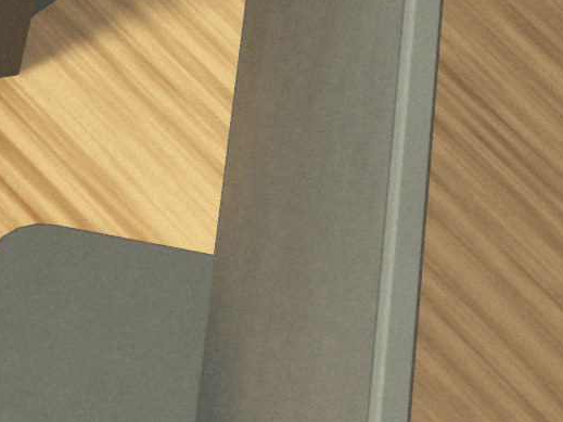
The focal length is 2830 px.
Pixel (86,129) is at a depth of 117.2 cm.
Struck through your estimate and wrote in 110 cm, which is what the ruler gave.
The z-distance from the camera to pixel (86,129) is 110 cm.
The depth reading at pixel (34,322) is 104 cm.
